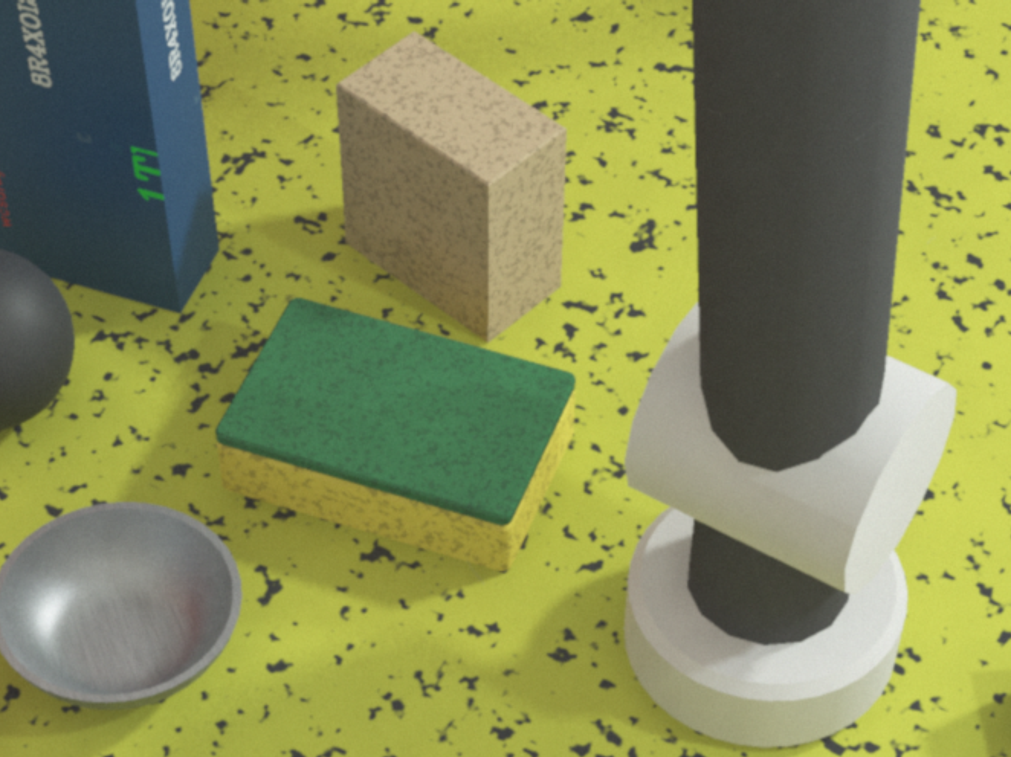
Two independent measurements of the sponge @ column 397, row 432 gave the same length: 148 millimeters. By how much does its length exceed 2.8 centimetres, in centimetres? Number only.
12

